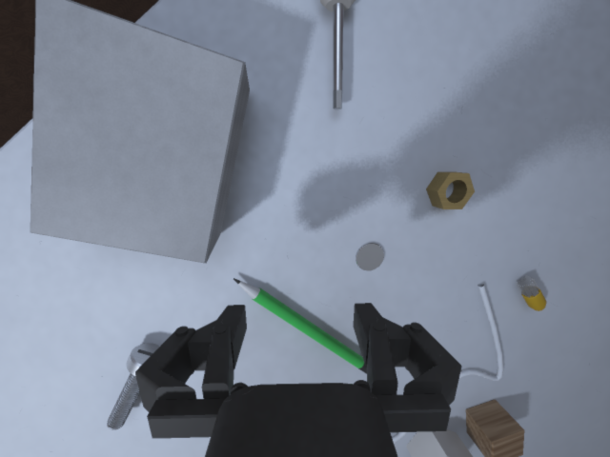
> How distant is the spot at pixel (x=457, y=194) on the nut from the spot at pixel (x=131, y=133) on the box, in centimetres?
roughly 20.4 cm
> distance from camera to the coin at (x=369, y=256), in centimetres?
19.9 cm, roughly.
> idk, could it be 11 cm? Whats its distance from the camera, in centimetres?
Around 19.9 cm.
